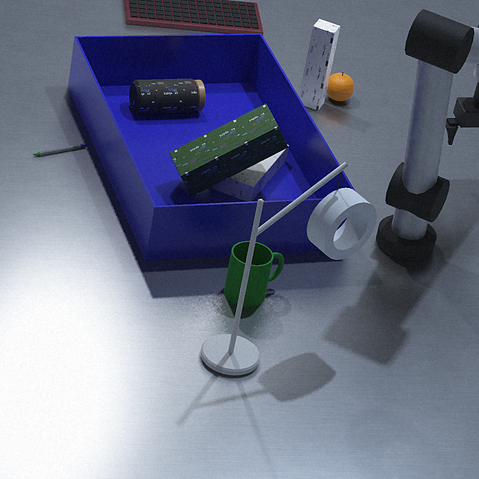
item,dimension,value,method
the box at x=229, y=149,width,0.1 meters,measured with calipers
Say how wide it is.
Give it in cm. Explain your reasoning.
True size ≈ 10.0 cm (as stated)
There's nothing to calculate: the width is 10.0 cm.
